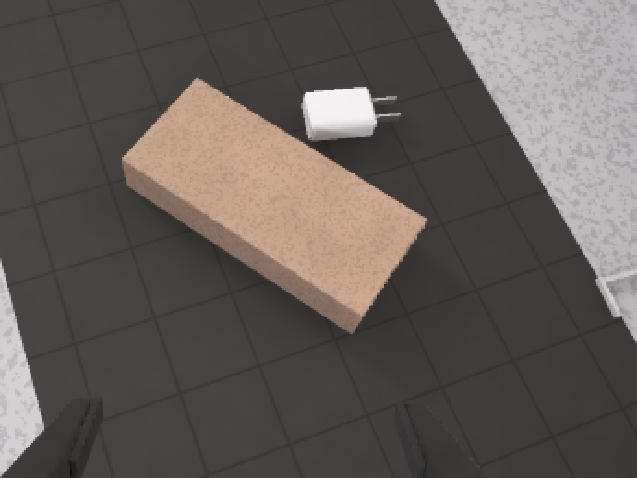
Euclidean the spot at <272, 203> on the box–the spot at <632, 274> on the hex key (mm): 222
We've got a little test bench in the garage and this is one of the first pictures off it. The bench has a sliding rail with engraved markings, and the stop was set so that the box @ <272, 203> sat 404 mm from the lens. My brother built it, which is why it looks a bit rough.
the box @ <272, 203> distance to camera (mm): 404
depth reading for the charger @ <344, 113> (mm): 455
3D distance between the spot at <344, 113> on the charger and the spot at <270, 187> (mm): 81
